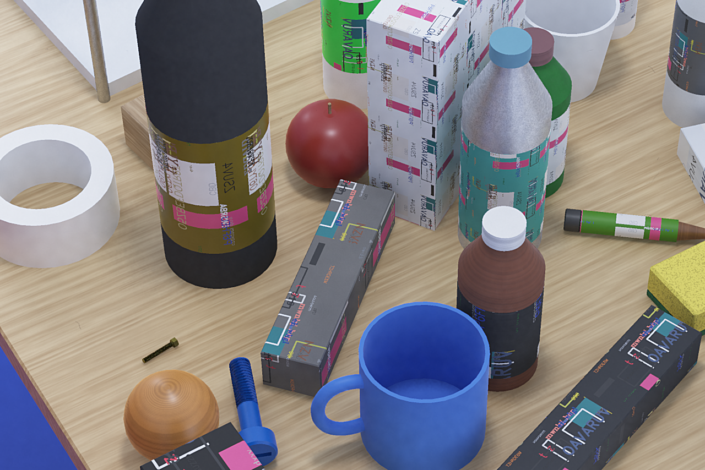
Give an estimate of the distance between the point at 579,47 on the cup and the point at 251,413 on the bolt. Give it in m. 0.42
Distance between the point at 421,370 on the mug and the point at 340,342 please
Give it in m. 0.07
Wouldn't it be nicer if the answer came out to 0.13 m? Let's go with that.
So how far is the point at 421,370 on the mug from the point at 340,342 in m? 0.07
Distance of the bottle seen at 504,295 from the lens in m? 1.34
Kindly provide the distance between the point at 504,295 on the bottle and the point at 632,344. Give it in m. 0.12
